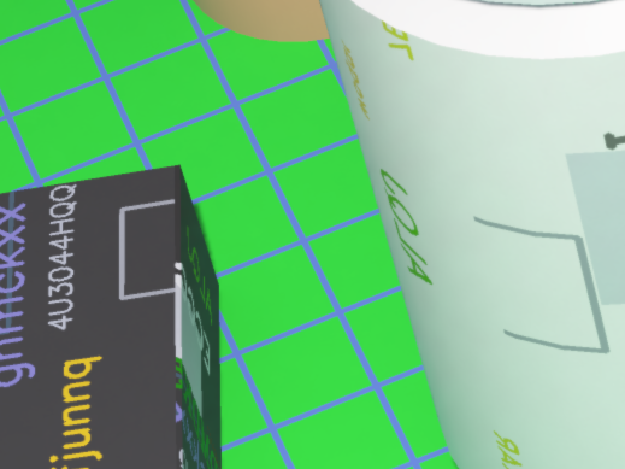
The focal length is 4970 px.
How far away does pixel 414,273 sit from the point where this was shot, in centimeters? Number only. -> 75
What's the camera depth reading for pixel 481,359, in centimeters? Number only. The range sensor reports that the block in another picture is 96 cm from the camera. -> 74.9
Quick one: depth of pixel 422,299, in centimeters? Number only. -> 75.4
